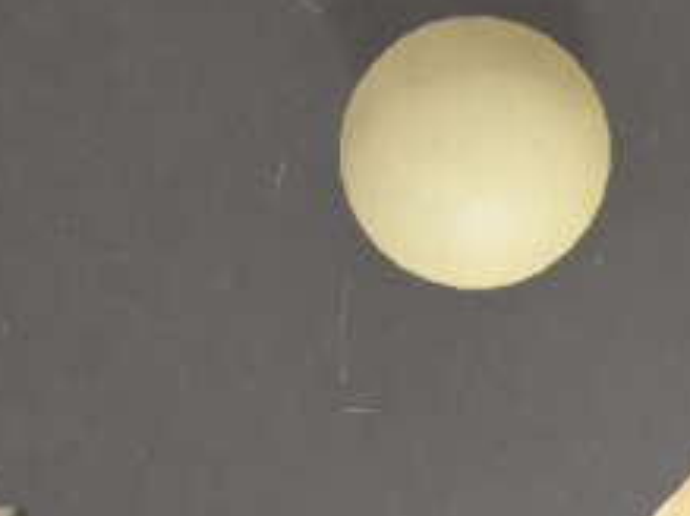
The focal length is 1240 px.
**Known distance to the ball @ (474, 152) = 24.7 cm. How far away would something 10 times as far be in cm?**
Going by the figure you gave, it's 247 cm.

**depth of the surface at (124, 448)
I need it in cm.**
35.2 cm from the camera.

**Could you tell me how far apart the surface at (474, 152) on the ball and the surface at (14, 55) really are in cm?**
Straight line: 15.3 cm.

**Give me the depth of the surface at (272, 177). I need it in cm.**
That's 32.6 cm.

